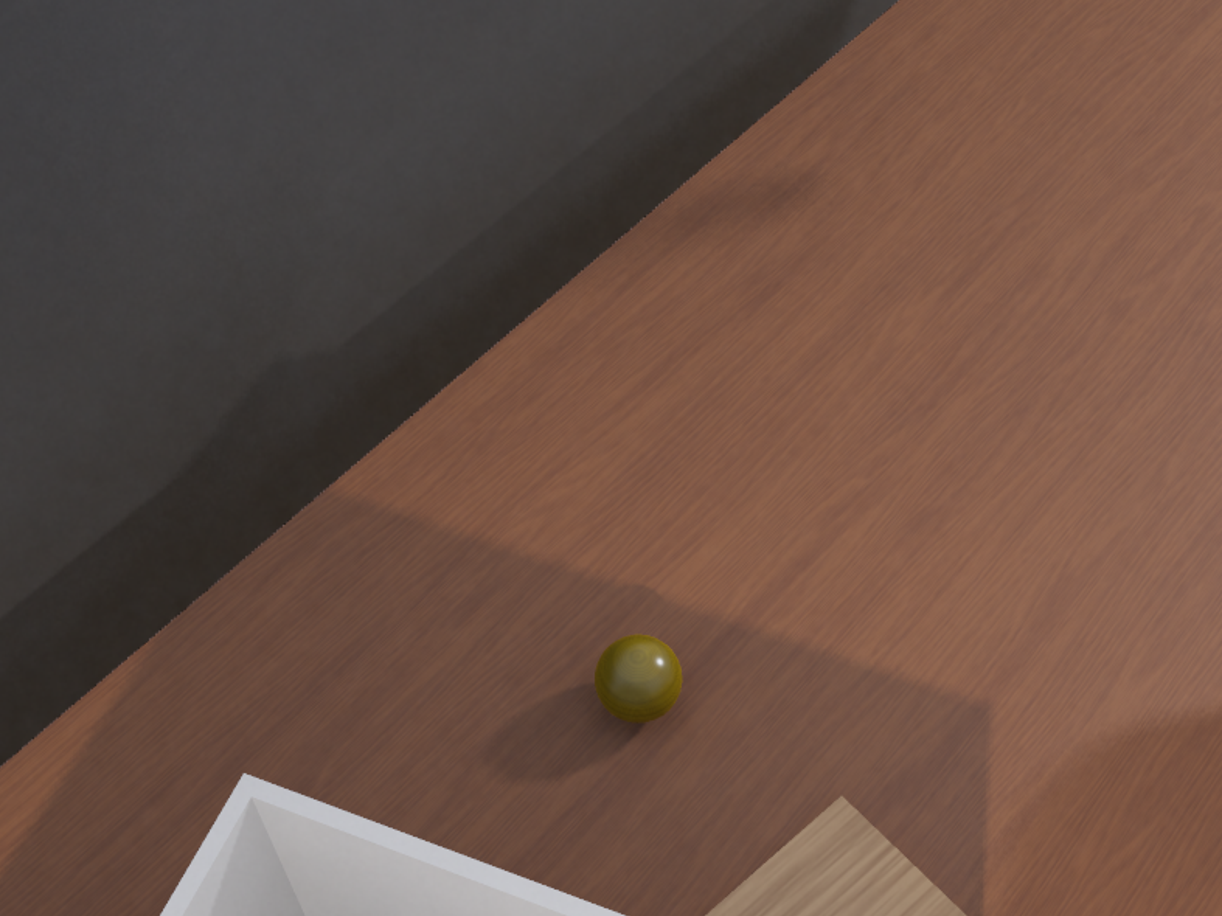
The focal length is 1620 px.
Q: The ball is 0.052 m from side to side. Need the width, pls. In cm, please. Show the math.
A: Actual size = 5.2 cm (as stated)
Answer: 5.2 cm
